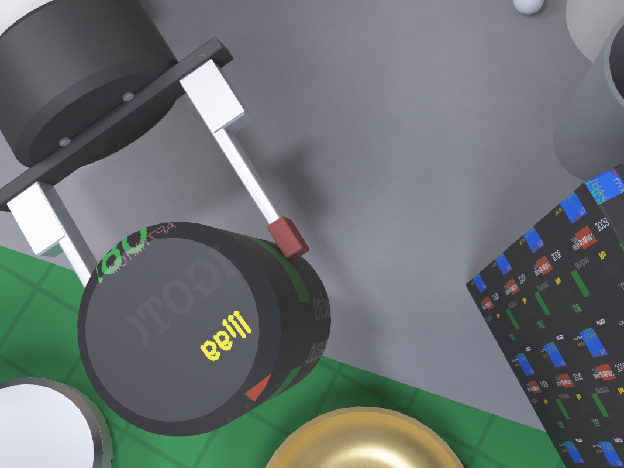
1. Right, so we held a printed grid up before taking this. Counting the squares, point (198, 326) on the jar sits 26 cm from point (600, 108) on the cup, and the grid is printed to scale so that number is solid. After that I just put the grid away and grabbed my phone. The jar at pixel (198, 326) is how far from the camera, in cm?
That's 28 cm.
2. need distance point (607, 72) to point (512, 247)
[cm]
I get 10 cm.
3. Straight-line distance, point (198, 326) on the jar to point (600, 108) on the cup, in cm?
It's 26 cm, as stated.
